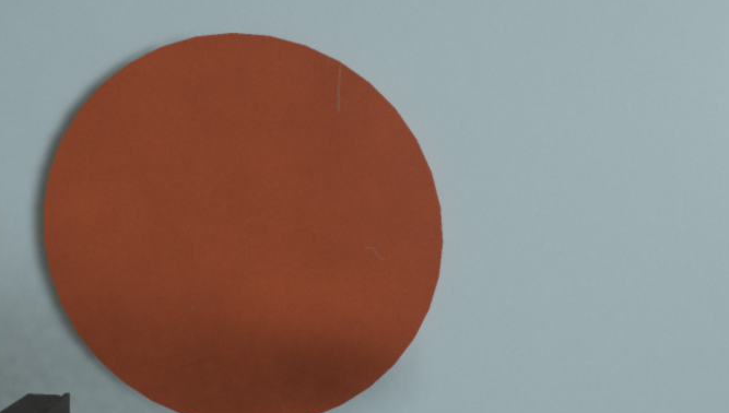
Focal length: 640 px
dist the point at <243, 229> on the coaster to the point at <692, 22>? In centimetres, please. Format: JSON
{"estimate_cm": 11.9}
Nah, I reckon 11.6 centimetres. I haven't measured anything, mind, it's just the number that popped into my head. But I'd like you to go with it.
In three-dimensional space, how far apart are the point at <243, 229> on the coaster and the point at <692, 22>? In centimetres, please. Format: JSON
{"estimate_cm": 11.9}
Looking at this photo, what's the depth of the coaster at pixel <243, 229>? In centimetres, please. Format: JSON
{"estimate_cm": 16.1}
